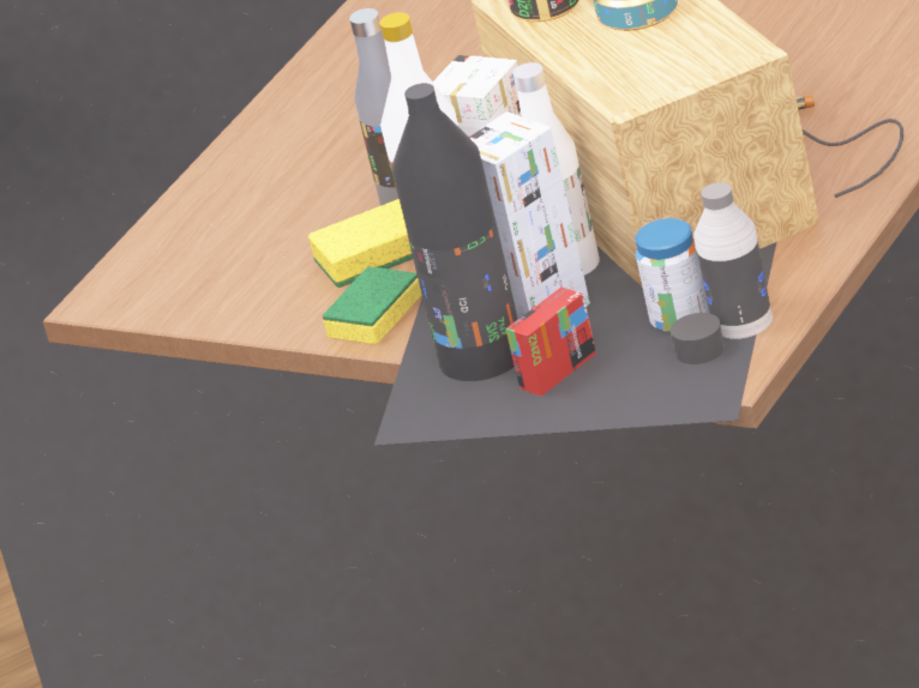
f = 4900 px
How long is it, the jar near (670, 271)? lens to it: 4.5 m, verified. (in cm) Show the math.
Distance from the camera ≈ 450.0 cm (from the question)
Opposite edges: (659, 219), (679, 318)
Size in the image = √((679 - 659)² + (318 - 219)²) = 101 px
True size = distance from the camera × size in the image / focal length = 450.0 × 101 / 4900 = 9.3 cm
